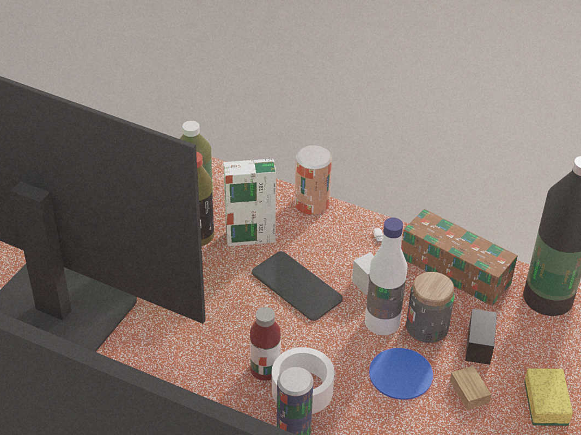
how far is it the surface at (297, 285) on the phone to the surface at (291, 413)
Looks like 0.34 m.
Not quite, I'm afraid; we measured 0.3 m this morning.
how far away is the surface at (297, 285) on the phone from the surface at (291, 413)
It comes to 0.3 m.
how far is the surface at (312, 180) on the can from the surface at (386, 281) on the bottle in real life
Straight line: 0.28 m.
